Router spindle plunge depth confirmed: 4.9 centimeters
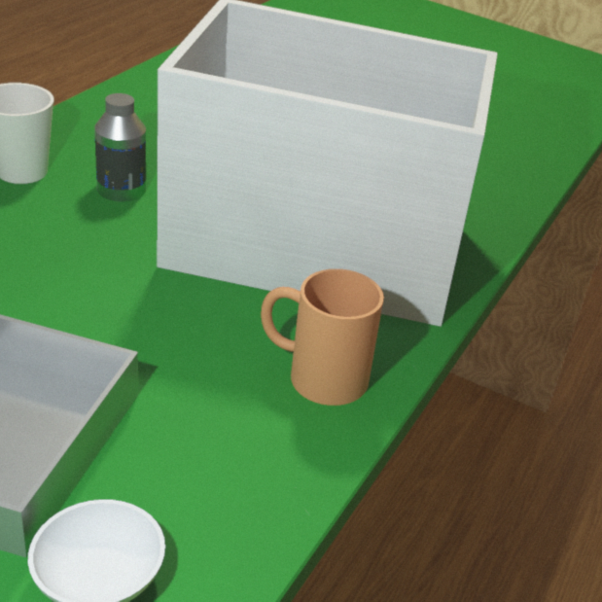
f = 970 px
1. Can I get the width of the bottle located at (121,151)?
Approximately 5.2 centimeters
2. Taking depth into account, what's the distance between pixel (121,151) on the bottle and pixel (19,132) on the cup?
Approximately 10.8 centimeters
